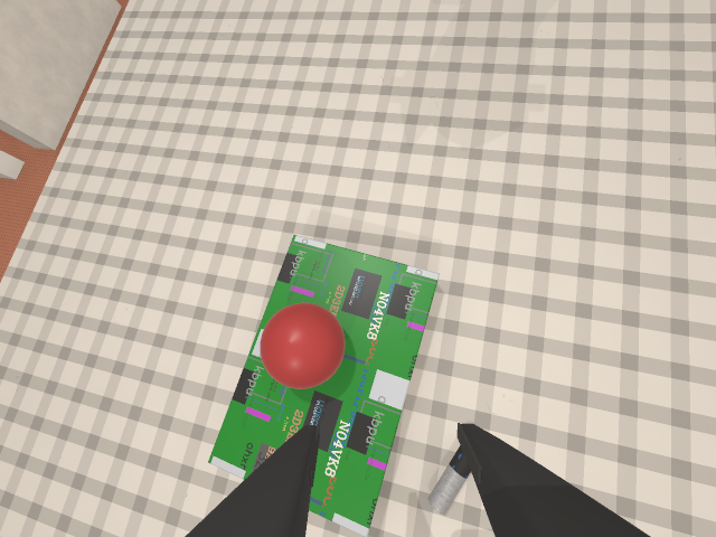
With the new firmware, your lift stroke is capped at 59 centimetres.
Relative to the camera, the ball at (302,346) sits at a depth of 18.7 centimetres.
